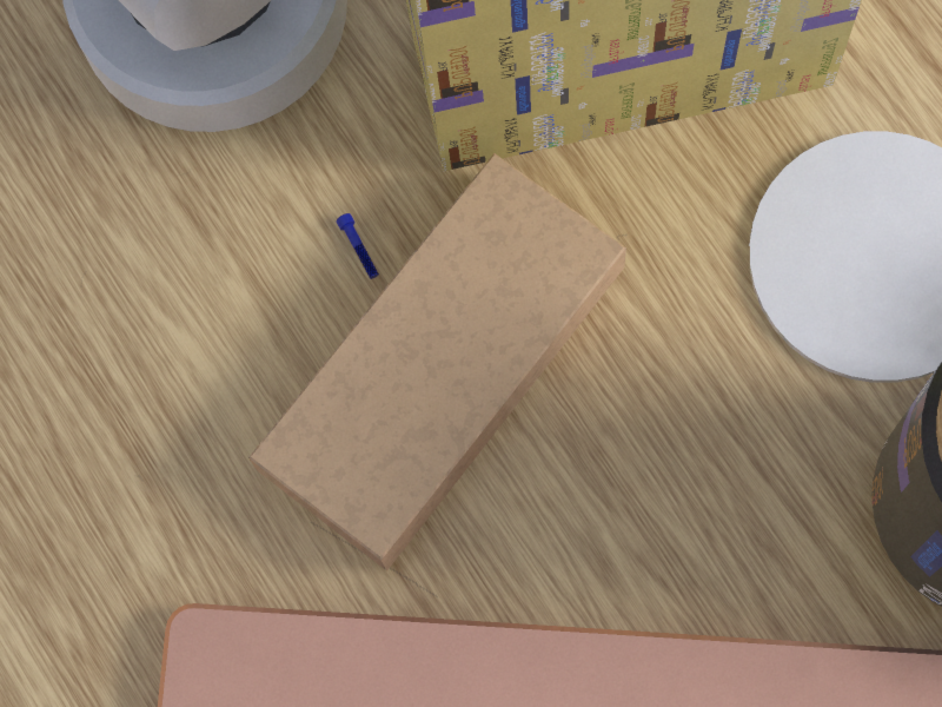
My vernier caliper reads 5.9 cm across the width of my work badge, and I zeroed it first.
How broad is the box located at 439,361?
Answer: 6.2 cm
